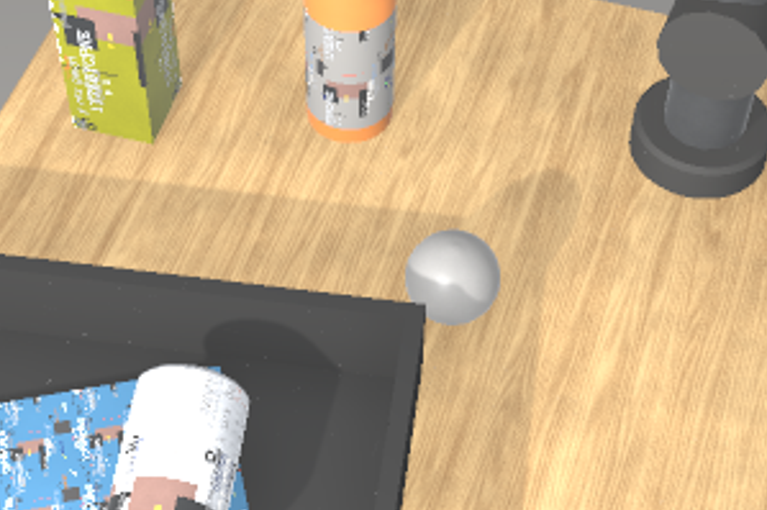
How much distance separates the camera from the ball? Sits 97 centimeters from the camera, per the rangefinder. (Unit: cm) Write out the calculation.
Depth = 97.0 cm, as given
There's nothing to calculate: the depth is 97.0 cm.
